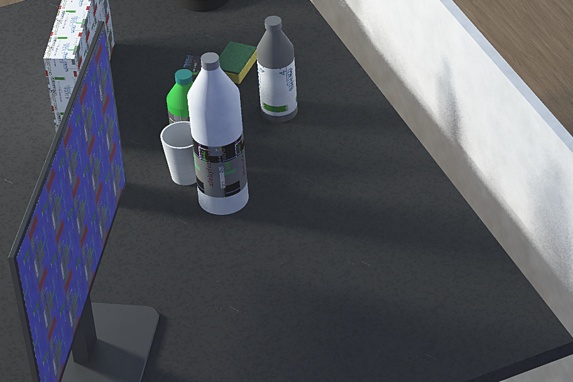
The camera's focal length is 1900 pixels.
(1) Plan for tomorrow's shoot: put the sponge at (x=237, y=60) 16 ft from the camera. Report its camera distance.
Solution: around 11.8 ft
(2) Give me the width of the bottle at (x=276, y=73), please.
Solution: around 0.2 ft
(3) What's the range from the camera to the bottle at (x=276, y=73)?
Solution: around 11.3 ft
